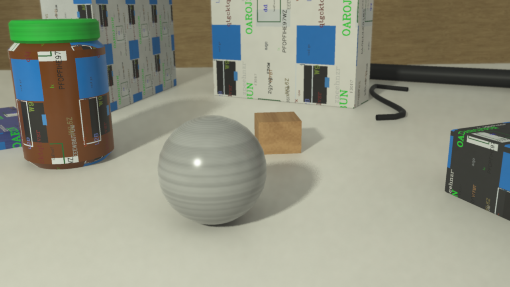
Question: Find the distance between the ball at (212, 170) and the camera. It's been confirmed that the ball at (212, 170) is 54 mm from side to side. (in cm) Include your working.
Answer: True size ~ 5.4 cm (given)
Endpoints: (157, 169), (266, 169)
Size in the image = 266 - 157 = 109 px
Focal length ~ 480 px
Depth = focal length * true size / size in the image = 480 * 5.4 / 109 = 23.8 cm
